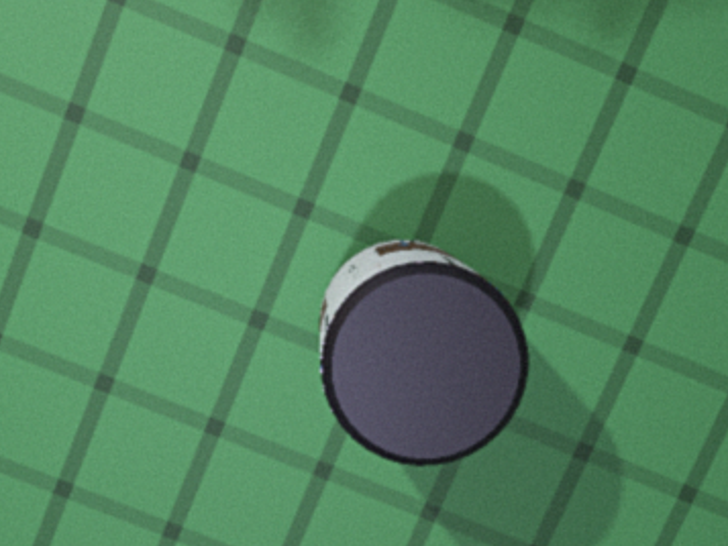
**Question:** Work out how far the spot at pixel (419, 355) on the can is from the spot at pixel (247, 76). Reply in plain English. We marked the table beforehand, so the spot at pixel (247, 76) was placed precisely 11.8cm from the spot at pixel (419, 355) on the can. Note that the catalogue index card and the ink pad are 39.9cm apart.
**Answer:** Straight line: 11.8cm.

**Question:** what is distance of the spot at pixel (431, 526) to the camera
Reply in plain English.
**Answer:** That's 36cm.

